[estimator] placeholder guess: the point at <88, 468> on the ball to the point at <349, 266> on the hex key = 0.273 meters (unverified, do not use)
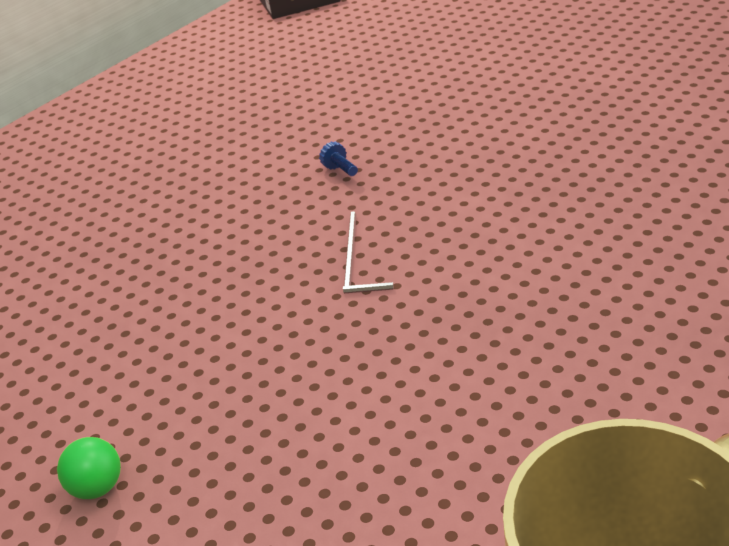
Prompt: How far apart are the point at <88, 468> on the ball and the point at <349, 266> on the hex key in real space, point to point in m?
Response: Roughly 0.202 meters

